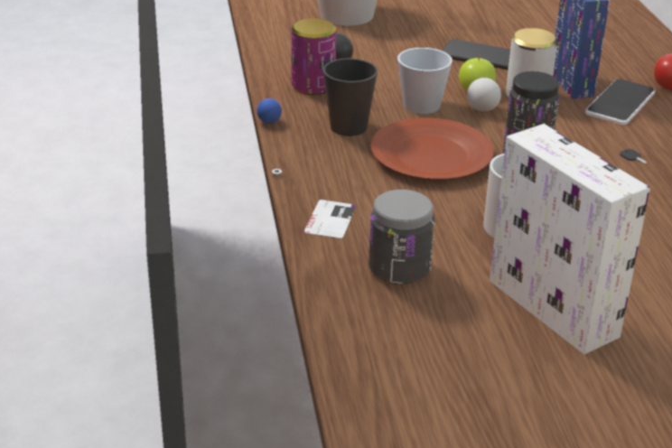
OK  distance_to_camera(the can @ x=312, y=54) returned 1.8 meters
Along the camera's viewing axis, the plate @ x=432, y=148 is 1.69 meters out.
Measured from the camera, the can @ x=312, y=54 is 1.8 meters away.
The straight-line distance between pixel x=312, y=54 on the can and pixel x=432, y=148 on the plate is 0.27 meters.
